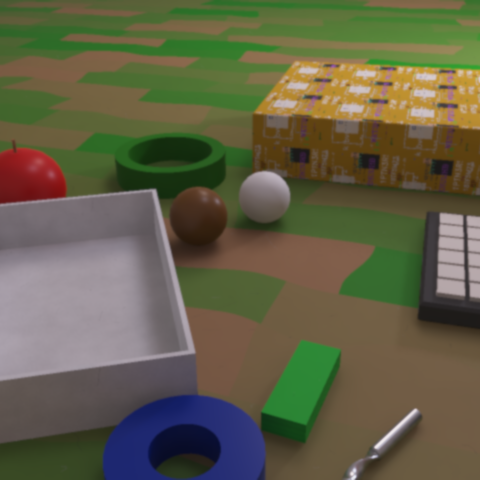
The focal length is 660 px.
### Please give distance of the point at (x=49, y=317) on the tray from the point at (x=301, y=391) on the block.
Estimated: 168mm.

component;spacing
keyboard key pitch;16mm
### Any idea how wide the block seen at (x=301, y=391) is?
I'd estimate 25mm.

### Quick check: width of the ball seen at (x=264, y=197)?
Maybe 38mm.

